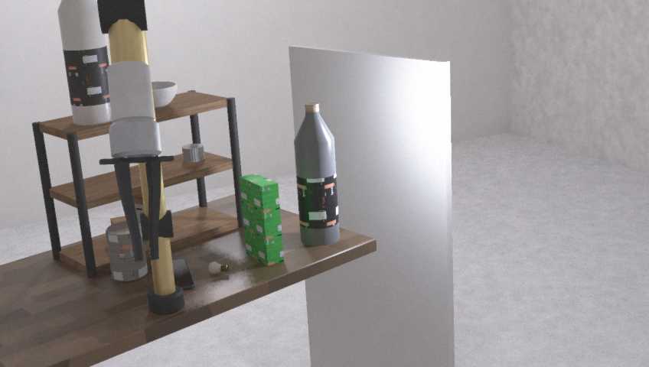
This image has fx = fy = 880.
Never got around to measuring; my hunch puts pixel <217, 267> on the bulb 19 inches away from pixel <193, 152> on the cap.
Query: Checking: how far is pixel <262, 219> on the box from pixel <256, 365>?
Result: Somewhere around 53.3 inches.
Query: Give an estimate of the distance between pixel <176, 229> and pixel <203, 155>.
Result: Straight line: 7.3 inches.
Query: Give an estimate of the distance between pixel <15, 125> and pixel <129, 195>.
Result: The distance is about 146.6 inches.
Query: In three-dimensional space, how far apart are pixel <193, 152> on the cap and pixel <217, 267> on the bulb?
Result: I'd say 13.8 inches.
